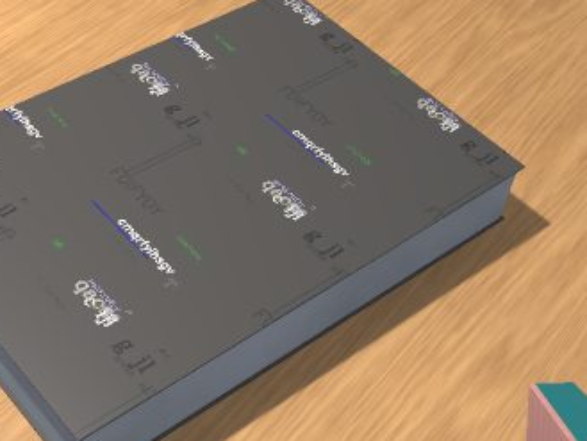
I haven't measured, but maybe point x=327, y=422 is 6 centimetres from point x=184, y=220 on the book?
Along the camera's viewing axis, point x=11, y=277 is 36 centimetres out.
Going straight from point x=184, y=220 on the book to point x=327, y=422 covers 9 centimetres.
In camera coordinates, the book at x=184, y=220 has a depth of 39 centimetres.
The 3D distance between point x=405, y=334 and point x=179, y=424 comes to 10 centimetres.
